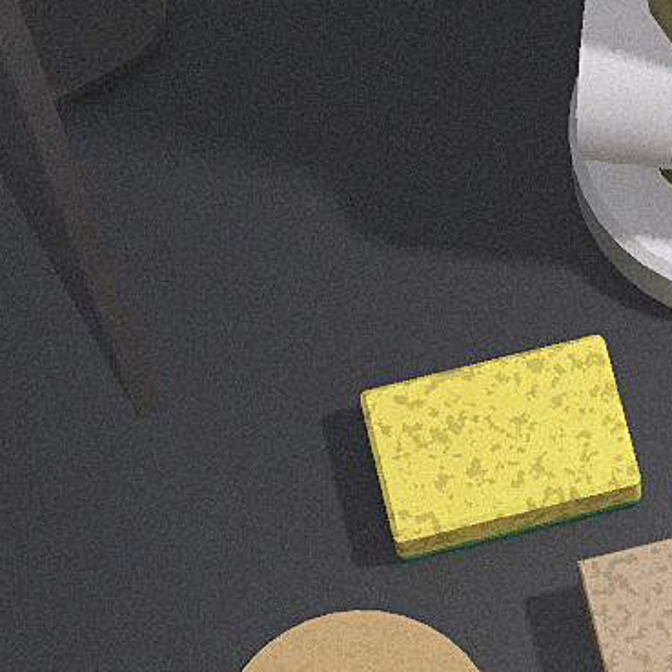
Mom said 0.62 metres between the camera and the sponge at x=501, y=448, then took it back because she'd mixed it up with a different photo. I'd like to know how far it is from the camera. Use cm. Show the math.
Actual size ≈ 5.9 cm
Opposite edges: (480, 362), (522, 532)
Apparent size = √((522 − 480)² + (532 − 362)²) = 175 px
Focal length ≈ 4490 px
Distance from the camera = focal length × actual size ÷ apparent size = 4490 × 5.9 ÷ 175 = 151.4 cm
